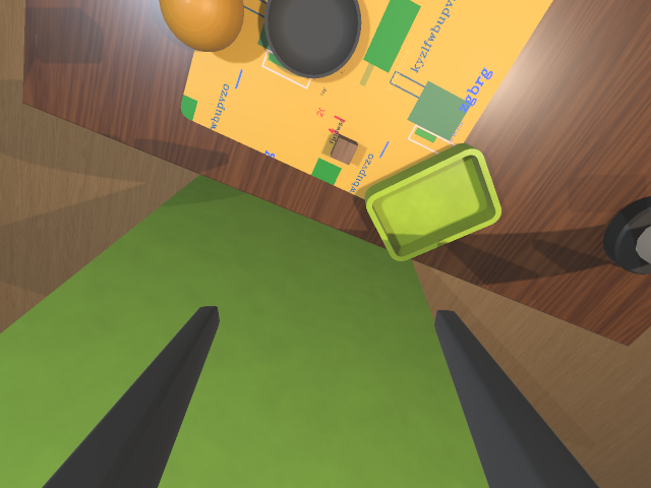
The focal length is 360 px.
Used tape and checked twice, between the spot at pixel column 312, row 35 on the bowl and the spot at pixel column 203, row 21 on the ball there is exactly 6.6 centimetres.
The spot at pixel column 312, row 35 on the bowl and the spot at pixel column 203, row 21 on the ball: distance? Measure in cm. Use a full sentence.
Taking depth into account, the spot at pixel column 312, row 35 on the bowl and the spot at pixel column 203, row 21 on the ball are 6.6 centimetres apart.
